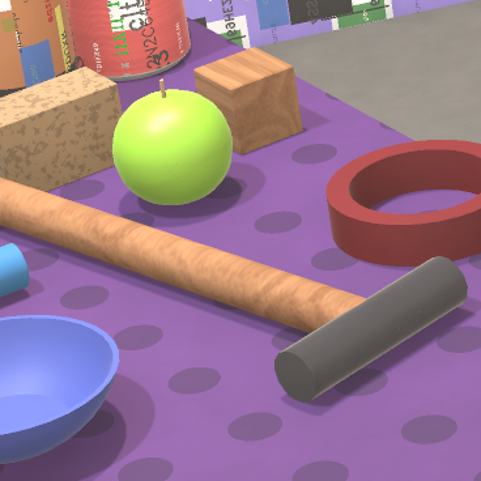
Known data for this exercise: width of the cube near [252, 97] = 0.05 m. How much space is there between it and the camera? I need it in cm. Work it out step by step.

Physical size ≈ 5.0 cm, as given
Endpoints: (221, 110), (294, 83)
Apparent size = √((294 - 221)² + (110 - 83)²) = 78 px
Focal length ≈ 2930 px
Distance = focal length · physical size / apparent size = 2930 · 5.0 / 78 = 187.8 cm
